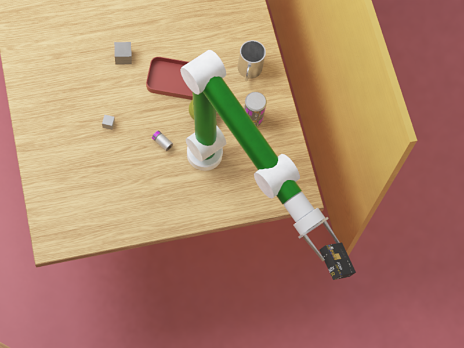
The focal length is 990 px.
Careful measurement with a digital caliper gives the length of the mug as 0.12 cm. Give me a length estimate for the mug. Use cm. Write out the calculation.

0.12 cm can't be right, so I'll go by the picture.
Distance from the camera: about 311.1 cm
Edge pixels: (248, 77), (254, 40)
Apparent span = sqrt((254 - 248)^2 + (77 - 40)^2) = 37 px
True span = distance from the camera * apparent span / focal length = 311.1 * 37 / 990 = 11.6 cm
